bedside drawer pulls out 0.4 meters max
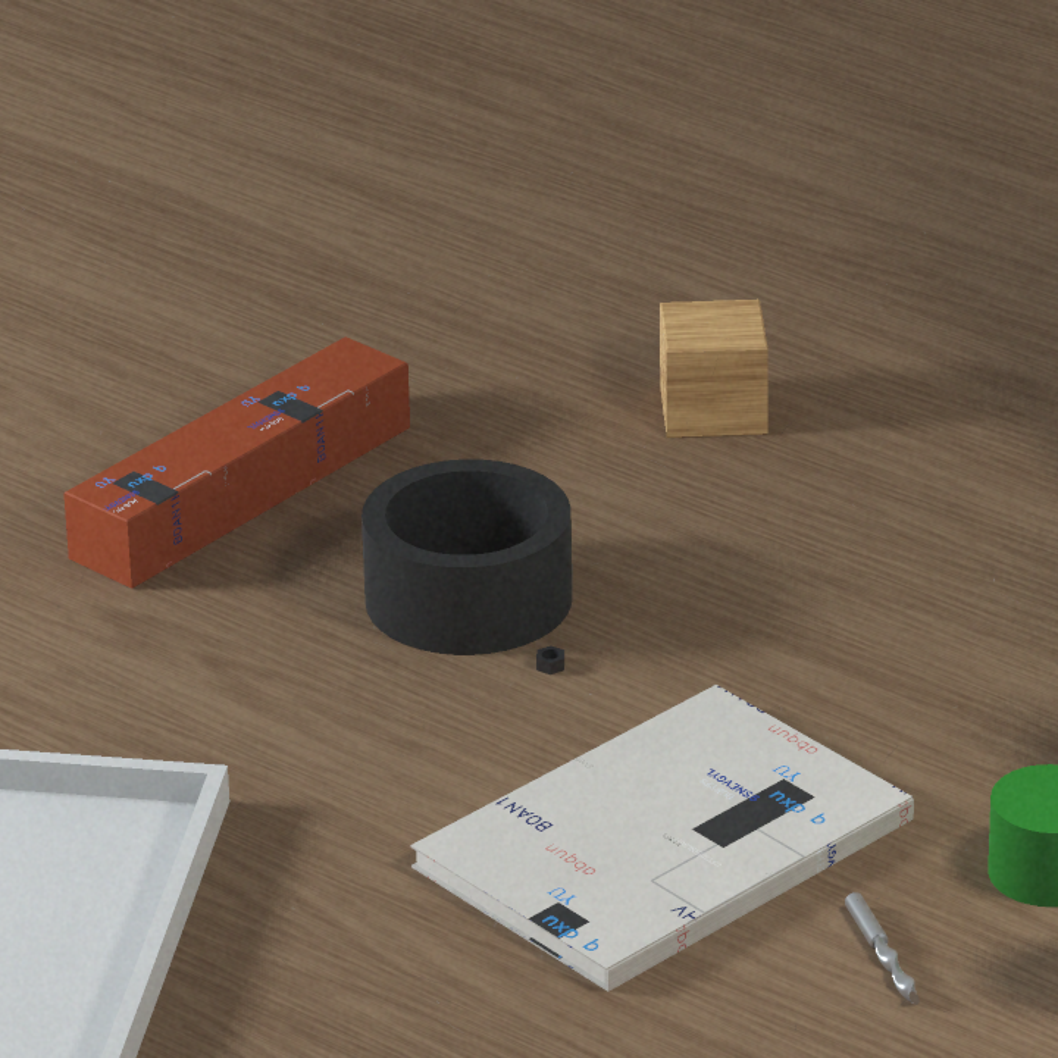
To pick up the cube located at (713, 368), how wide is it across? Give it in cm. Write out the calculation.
Distance ≈ 256.8 cm
Opposite edges: (660, 368), (767, 368)
Apparent size = 767 − 660 = 107 px
Focal length ≈ 5200 px
Physical size = distance × apparent size / focal length = 256.8 × 107 / 5200 = 5.3 cm
